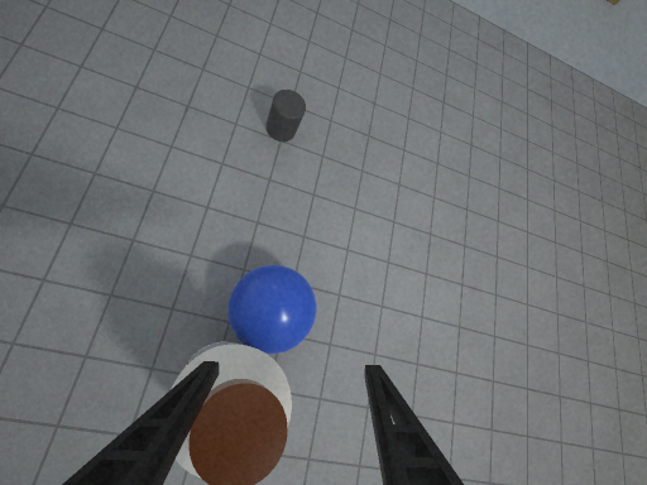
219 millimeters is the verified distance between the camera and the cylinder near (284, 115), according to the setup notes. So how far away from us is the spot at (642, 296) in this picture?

333 millimeters.

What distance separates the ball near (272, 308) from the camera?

167 millimeters.

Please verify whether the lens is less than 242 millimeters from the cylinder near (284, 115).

Yep.

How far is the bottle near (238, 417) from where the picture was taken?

92 millimeters.

